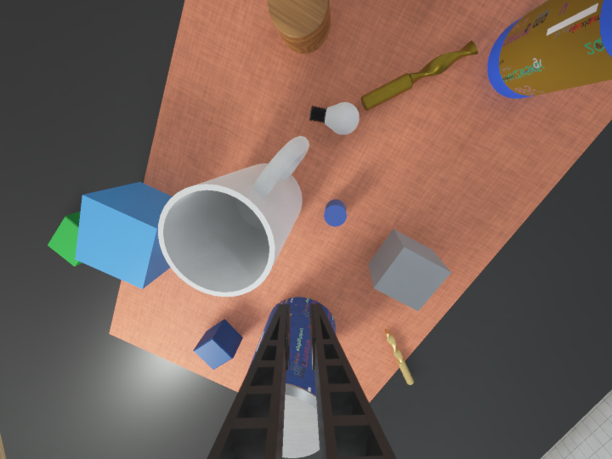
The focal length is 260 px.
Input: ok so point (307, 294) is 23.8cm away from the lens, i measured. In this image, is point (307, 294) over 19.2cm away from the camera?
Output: Yes.
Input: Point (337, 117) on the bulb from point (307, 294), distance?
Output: 15.1cm.
